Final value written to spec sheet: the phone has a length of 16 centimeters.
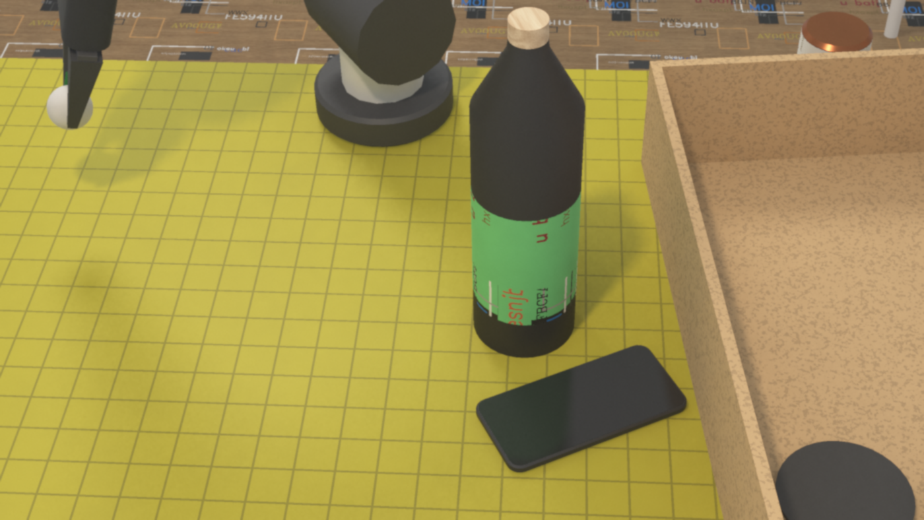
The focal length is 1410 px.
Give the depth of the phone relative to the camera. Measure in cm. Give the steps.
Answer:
True size: about 16.0 cm (given)
Endpoints: (492, 440), (668, 374)
Size in the image = sqrt((668 - 492)^2 + (440 - 374)^2) = 188 px
Distance from the camera = focal length * true size / size in the image = 1410 * 16.0 / 188 = 120.0 cm
